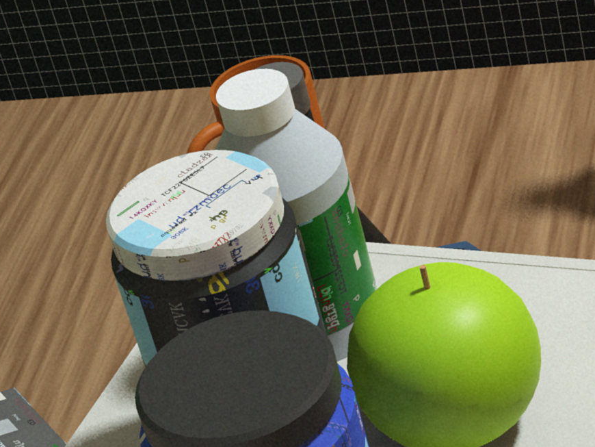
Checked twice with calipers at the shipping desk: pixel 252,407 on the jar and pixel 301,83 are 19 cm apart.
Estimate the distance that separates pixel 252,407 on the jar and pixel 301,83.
19 cm
